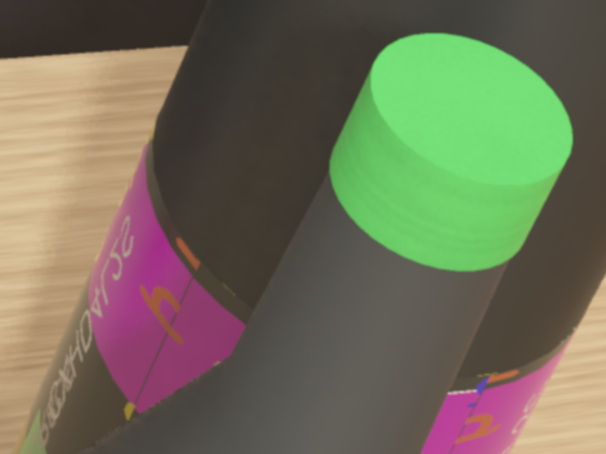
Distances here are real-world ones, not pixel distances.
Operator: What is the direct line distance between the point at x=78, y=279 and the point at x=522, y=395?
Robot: about 8.6in
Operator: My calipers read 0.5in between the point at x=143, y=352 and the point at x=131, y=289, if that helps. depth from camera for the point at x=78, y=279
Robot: about 42.9in
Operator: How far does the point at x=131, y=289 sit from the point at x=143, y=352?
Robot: 0.5in
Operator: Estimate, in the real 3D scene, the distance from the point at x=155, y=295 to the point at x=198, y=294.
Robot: about 0.5in
